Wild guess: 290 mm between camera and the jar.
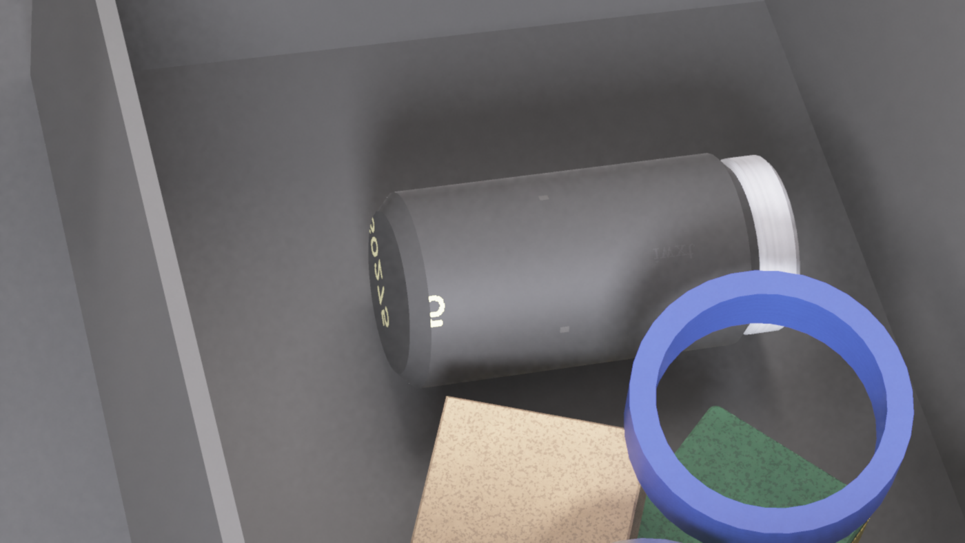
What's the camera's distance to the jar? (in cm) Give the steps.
Physical size ≈ 15.3 cm
Edge pixels: (372, 294), (798, 241)
Apparent size = sqrt((798 - 372)^2 + (294 - 241)^2) = 429 px
Focal length ≈ 3120 px
Depth = focal length * physical size / apparent size = 3120 * 15.3 / 429 = 111.3 cm
